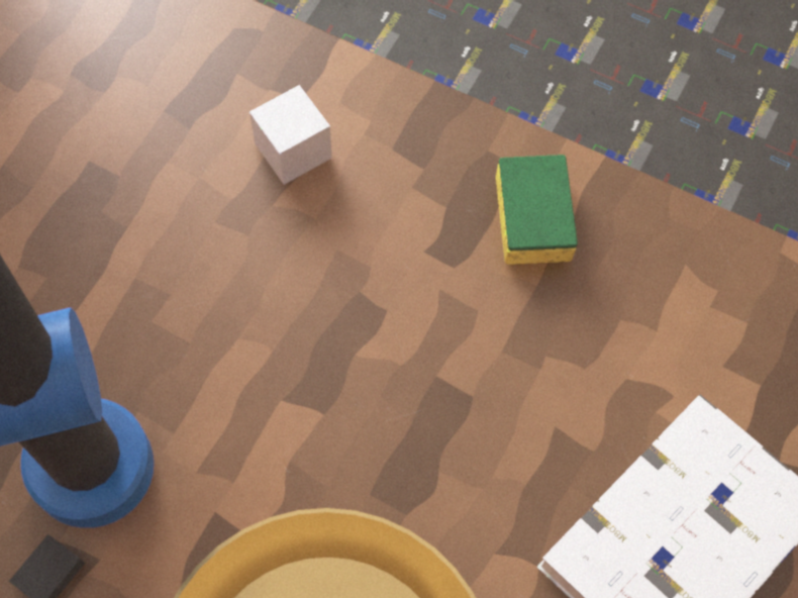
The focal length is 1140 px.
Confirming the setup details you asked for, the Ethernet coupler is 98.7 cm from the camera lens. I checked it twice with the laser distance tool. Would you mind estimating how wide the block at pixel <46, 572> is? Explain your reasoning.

Depth ≈ 84.0 cm
Opposite edges: (27, 595), (66, 548)
Span in pixels = √((66 − 27)² + (595 − 548)²) = 61 px
Real span = depth × span in pixels / focal length = 84.0 × 61 / 1140 = 4.5 cm
